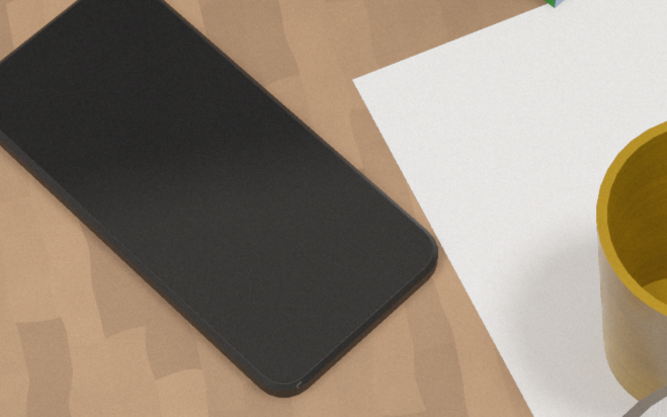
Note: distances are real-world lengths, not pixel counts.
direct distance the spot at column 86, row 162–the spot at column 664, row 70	19 cm
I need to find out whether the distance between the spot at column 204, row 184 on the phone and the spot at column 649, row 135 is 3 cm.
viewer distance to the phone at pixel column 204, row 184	76 cm
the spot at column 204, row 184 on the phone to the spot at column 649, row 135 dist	15 cm
